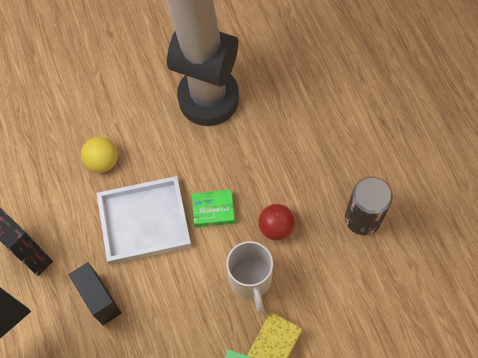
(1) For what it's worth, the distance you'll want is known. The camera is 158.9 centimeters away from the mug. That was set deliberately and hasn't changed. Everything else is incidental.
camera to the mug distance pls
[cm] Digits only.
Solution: 158.9
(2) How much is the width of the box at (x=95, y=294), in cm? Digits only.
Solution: 5.1
